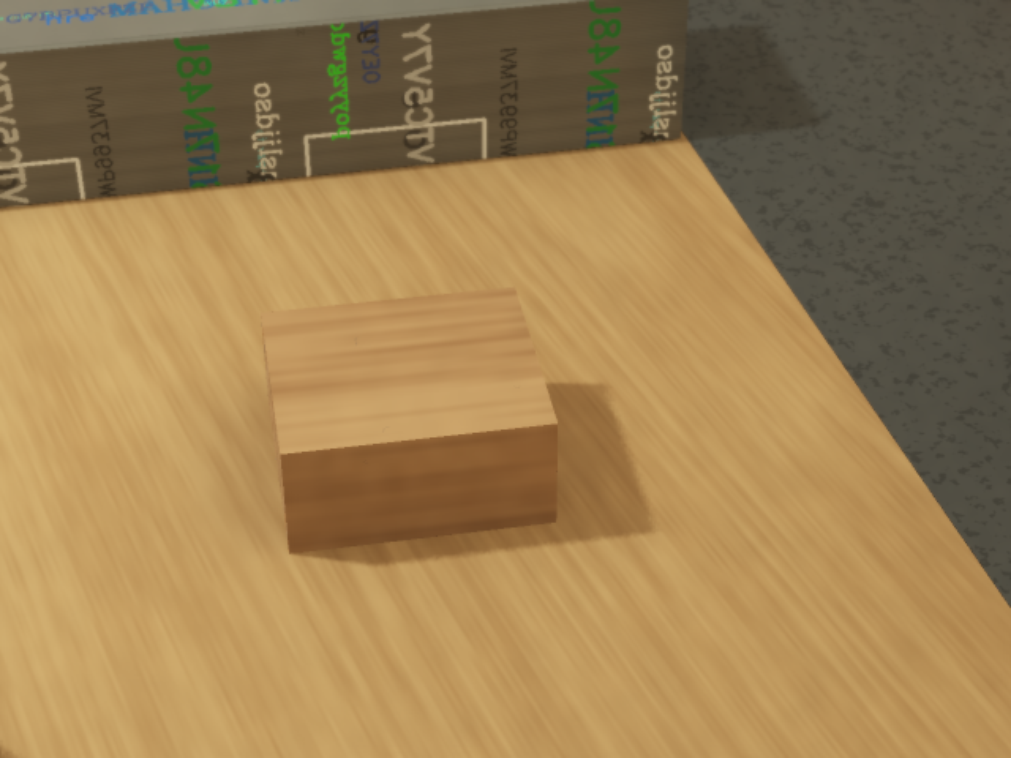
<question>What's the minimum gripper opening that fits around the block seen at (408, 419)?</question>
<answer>Approximately 4.7 cm</answer>
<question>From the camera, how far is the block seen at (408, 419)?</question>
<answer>Approximately 34.4 cm</answer>
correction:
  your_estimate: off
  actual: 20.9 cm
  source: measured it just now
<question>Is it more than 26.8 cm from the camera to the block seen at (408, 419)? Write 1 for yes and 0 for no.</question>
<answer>0</answer>
